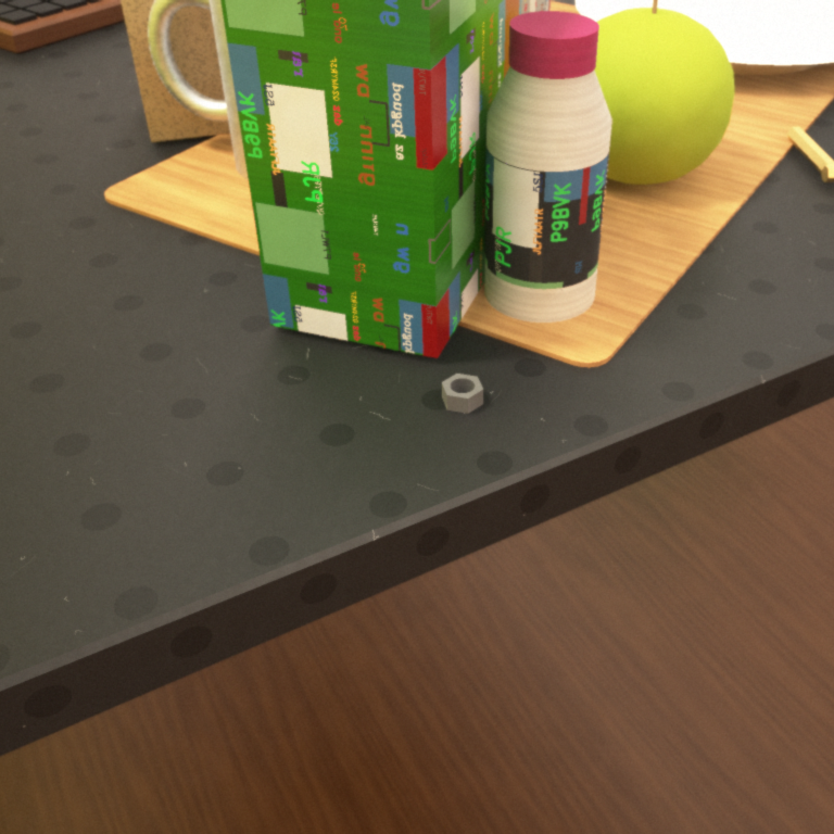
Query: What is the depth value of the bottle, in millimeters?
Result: Close to 331mm.
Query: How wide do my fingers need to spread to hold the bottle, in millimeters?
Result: It's about 43mm across.
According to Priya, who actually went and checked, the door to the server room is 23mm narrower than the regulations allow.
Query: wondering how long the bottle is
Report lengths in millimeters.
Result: I'd say 109mm.
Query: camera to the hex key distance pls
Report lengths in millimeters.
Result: About 475mm.
